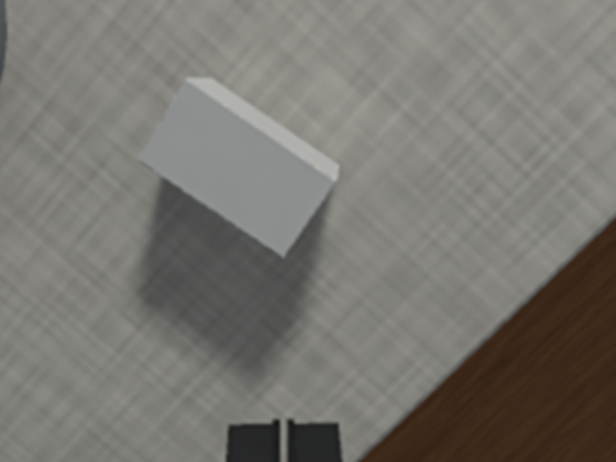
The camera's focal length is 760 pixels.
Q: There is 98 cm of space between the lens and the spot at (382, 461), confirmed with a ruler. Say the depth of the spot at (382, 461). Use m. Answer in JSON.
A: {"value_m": 0.98}
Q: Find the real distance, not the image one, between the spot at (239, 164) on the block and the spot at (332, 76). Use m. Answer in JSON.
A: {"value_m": 0.047}
